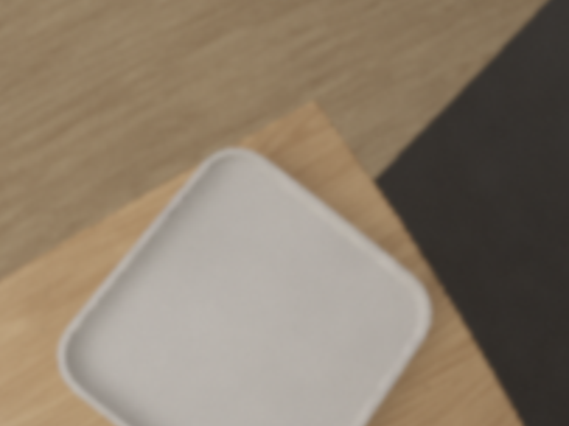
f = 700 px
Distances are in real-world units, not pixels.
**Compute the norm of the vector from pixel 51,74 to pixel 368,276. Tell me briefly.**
Pixel 51,74 and pixel 368,276 are 39.4 in apart.

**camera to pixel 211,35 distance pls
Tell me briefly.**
In camera coordinates, pixel 211,35 has a depth of 50.8 in.

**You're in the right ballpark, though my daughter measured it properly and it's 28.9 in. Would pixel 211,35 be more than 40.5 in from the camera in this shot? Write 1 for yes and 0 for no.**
0

